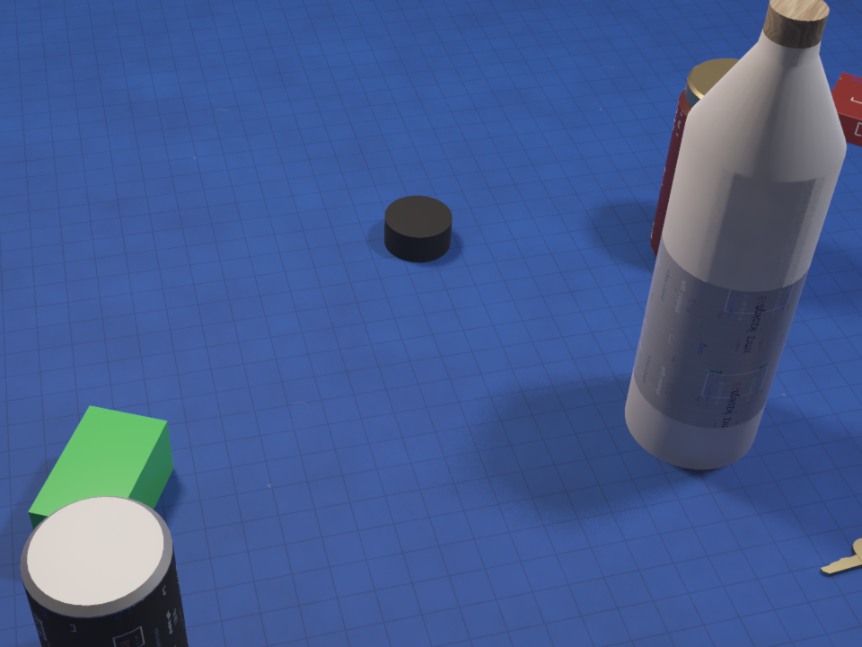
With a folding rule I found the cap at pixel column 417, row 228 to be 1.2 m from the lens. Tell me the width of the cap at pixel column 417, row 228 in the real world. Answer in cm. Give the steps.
Distance from the camera = 120.0 cm (your figure)
Endpoints: (384, 228), (451, 228)
Size in pixels = 451 - 384 = 67 px
Focal length ≈ 1280 px
True size = distance from the camera × size in pixels / focal length = 120.0 × 67 / 1280 = 6.3 cm
